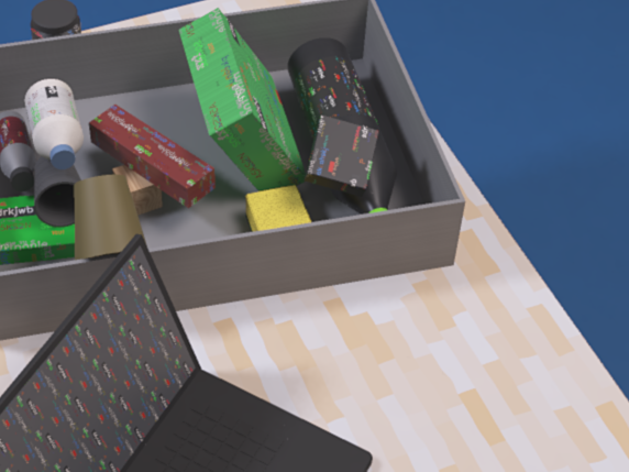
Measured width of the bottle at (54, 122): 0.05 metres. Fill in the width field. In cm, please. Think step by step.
Actual size ≈ 5.0 cm (your figure)
There's nothing to calculate: the width is 5.0 cm.
